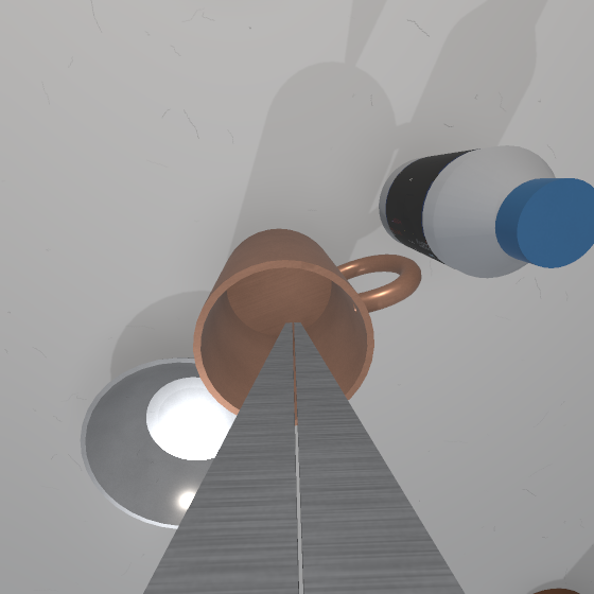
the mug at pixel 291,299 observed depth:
254 mm
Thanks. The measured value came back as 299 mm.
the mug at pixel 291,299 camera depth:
299 mm
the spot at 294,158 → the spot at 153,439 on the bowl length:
258 mm
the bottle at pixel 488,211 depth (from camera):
169 mm
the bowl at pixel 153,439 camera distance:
327 mm
